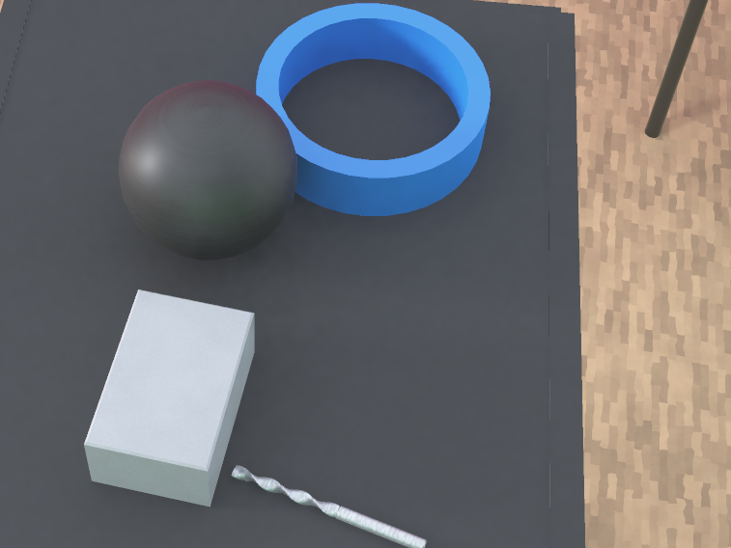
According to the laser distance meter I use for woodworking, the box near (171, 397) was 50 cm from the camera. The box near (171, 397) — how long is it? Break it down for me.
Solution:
Depth = 50.0 cm, as given
Endpoints: (142, 491), (197, 301)
Size in pixels = √((197 − 142)² + (491 − 301)²) = 198 px
Focal length ≈ 1420 px
Real size = depth × size in pixels ÷ focal length = 50.0 × 198 ÷ 1420 = 7.0 cm
